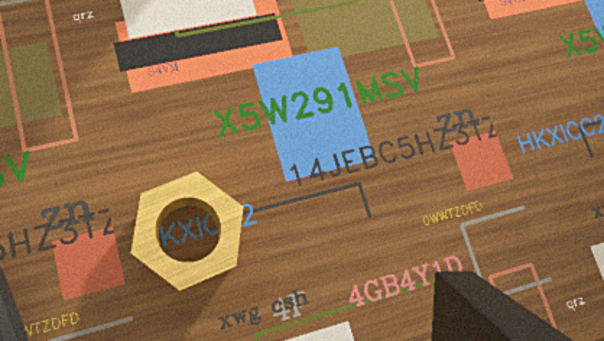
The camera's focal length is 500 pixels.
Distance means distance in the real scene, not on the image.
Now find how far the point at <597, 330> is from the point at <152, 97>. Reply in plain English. About 21.8 cm, straight-line.
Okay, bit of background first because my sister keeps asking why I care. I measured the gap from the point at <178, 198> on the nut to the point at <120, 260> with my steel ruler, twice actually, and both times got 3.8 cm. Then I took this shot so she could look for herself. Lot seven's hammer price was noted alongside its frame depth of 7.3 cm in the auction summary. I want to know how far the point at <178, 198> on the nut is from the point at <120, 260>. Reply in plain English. It's 3.8 cm, as stated.
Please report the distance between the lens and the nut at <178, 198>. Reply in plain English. That's 18.8 cm.
